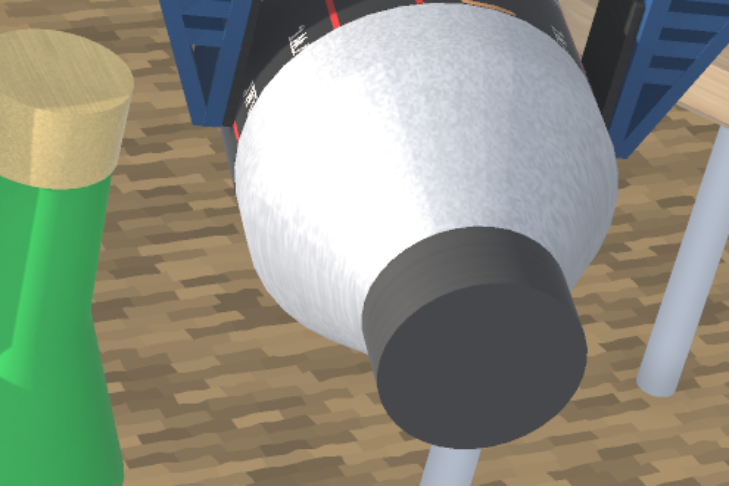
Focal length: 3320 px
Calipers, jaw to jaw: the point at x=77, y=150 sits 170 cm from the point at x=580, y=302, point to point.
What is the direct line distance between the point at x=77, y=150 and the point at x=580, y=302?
170 cm
